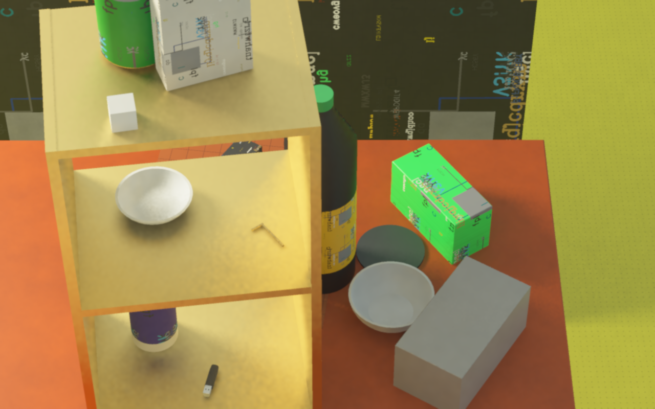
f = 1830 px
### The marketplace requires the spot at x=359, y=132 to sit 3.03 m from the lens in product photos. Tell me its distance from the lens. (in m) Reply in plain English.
It's about 2.87 m away.

